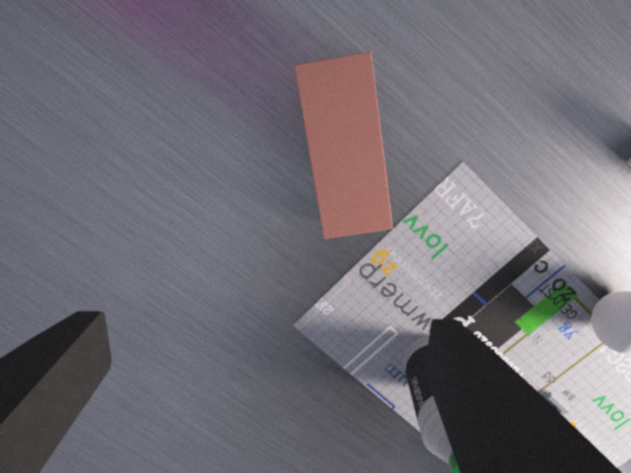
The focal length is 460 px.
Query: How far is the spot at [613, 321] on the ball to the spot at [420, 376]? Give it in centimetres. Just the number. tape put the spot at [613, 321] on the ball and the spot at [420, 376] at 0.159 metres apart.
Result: 15.9
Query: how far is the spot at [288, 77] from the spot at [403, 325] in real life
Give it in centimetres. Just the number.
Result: 23.6
